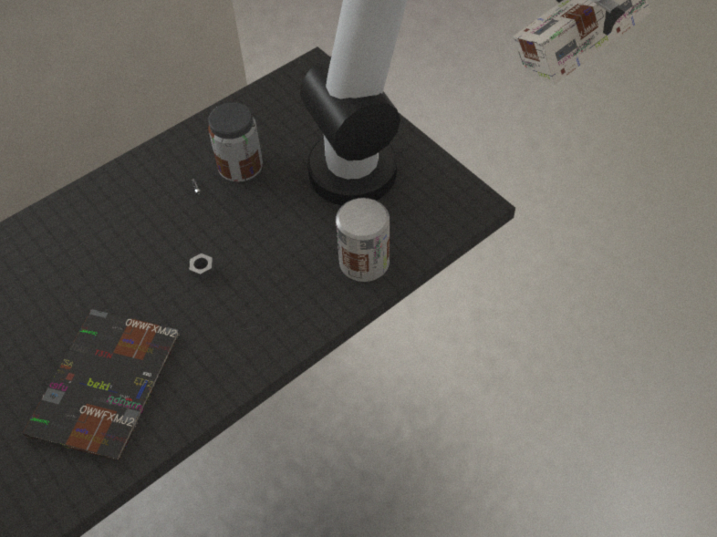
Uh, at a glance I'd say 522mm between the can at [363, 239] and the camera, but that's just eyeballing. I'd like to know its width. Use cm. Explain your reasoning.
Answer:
Distance: about 116.1 cm
Edges: (337, 239), (389, 239)
Span in the image = 389 - 337 = 52 px
Focal length: about 840 px
Physical span = distance * span in the image / focal length = 116.1 * 52 / 840 = 7.2 cm
